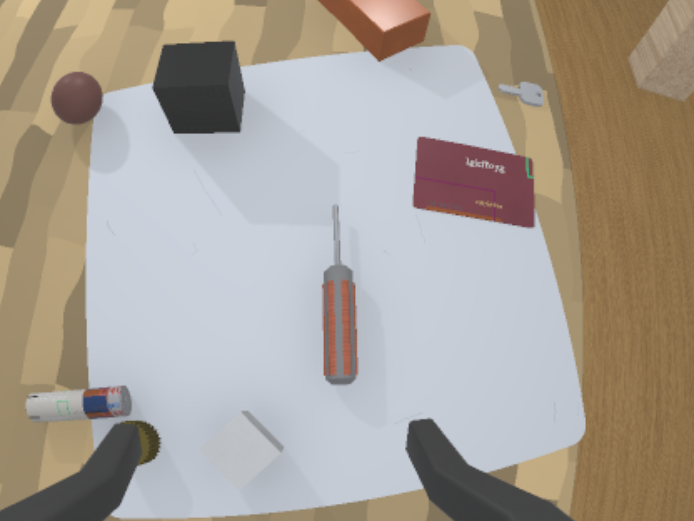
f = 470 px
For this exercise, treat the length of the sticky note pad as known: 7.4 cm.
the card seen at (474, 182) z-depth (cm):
30.3
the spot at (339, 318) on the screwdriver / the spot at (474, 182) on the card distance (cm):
13.2
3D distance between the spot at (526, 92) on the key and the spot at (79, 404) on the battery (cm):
37.3
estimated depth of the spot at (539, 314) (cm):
28
